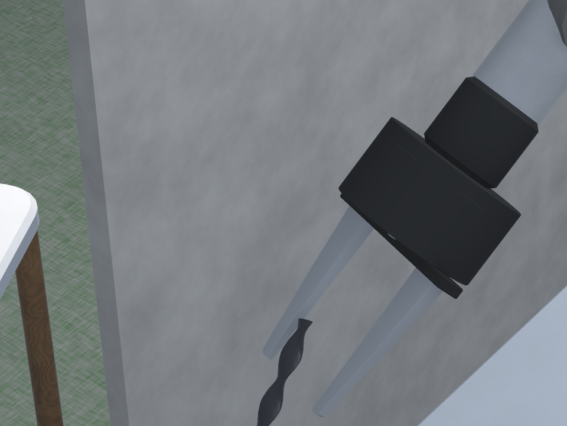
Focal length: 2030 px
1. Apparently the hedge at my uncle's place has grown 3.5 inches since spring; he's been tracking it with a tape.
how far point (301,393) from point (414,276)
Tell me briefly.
Taking depth into account, point (301,393) and point (414,276) are 27.6 inches apart.
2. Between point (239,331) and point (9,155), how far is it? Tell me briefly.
Between point (9,155) and point (239,331), the distance is 53.4 inches.
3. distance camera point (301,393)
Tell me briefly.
The distance from the camera to point (301,393) is 66 inches.
